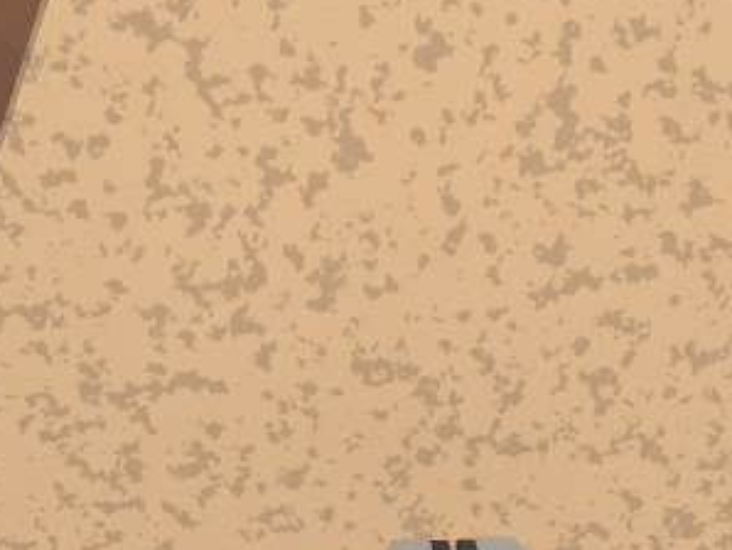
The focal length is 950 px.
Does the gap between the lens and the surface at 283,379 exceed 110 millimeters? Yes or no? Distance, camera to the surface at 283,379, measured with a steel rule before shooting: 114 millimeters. Yes.
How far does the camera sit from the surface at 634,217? 112 millimeters.
